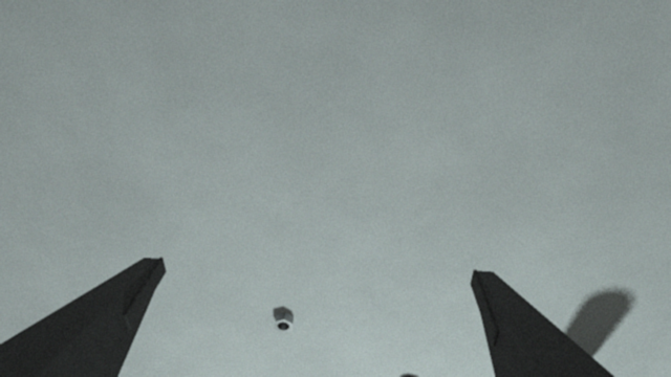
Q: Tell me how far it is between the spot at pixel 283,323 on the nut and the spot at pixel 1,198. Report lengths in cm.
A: The vector from the spot at pixel 283,323 on the nut to the spot at pixel 1,198 has a length of 20 cm.
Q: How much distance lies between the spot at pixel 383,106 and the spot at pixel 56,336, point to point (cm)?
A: The spot at pixel 383,106 and the spot at pixel 56,336 are 17 cm apart.
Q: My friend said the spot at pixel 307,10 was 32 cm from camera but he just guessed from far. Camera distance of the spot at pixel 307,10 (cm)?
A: Measured from the camera, the spot at pixel 307,10 is 19 cm away.
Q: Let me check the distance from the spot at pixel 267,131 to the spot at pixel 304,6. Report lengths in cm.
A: Straight-line distance, the spot at pixel 267,131 to the spot at pixel 304,6: 7 cm.
